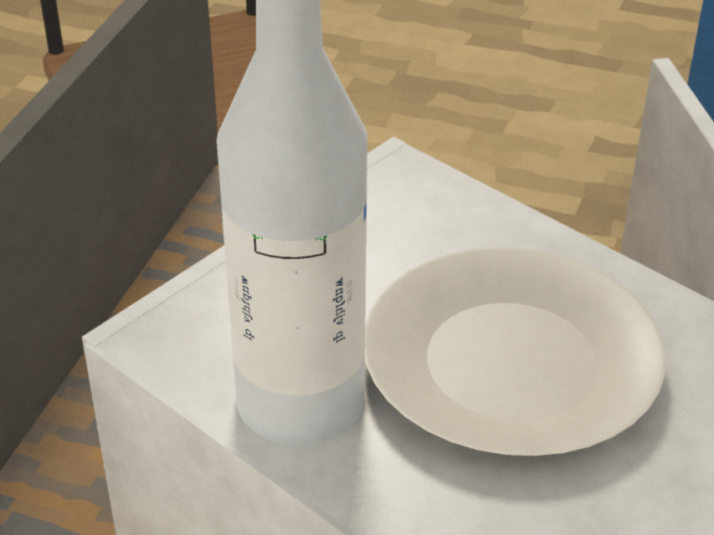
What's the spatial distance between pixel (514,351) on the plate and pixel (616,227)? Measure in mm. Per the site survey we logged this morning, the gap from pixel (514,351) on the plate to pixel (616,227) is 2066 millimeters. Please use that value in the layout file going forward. 2066 millimeters
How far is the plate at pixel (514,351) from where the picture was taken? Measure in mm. 836 millimeters
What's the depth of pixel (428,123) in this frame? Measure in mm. 3141 millimeters
